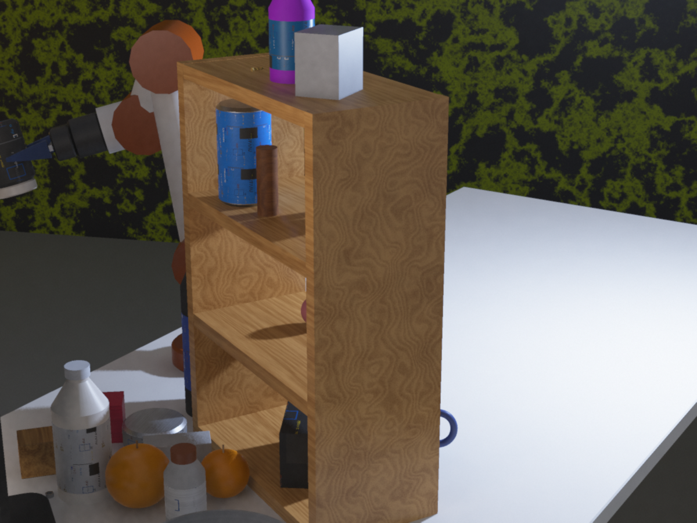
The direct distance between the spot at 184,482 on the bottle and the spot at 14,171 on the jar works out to 0.61m.
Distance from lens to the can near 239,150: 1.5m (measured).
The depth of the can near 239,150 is 1.5m.
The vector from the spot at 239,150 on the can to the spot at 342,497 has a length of 0.42m.
